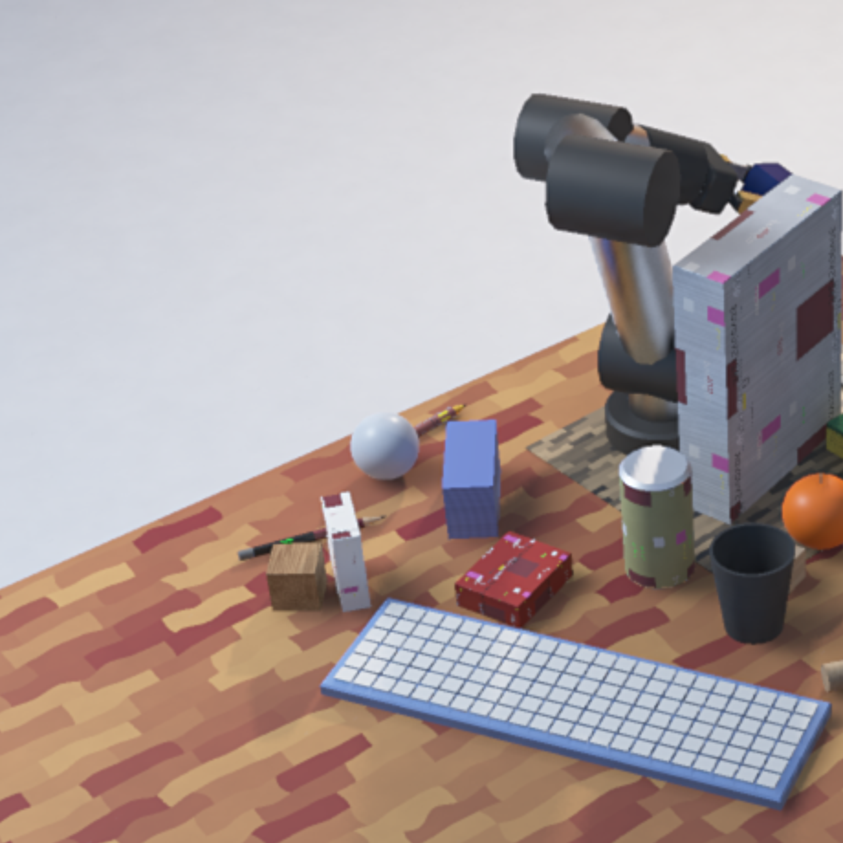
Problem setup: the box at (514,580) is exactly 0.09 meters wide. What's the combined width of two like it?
0.18 meters
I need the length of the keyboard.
0.43 meters
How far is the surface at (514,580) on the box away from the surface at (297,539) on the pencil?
0.23 meters
